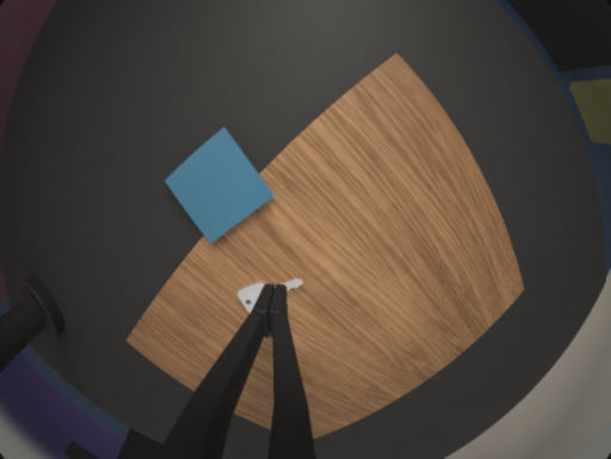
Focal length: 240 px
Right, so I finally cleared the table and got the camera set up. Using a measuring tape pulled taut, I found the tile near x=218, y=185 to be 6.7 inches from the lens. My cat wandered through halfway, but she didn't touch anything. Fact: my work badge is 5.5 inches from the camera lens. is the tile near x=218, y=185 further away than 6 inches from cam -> yes
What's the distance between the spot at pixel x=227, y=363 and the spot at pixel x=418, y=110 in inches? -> about 8.5 inches
